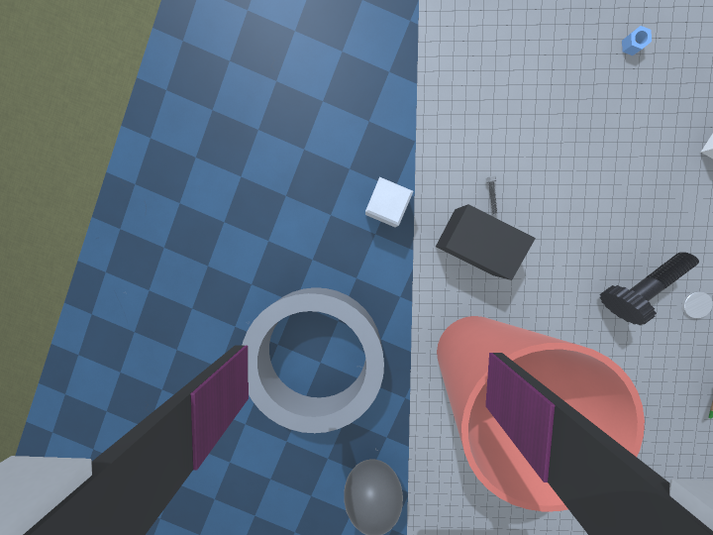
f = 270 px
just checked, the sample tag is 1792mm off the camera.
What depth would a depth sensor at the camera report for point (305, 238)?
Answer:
205mm
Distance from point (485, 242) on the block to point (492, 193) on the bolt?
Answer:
43mm
